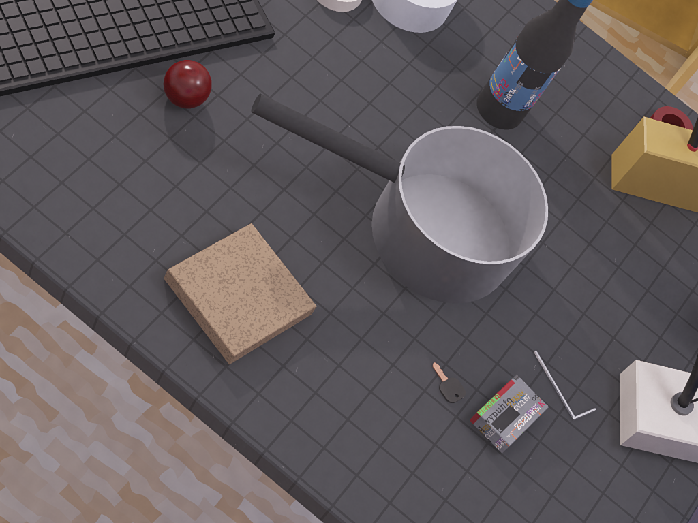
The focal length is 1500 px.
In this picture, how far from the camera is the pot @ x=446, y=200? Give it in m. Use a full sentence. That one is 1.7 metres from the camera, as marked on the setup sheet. Seen from the camera, the pot @ x=446, y=200 lies at a depth of 1.7 metres.
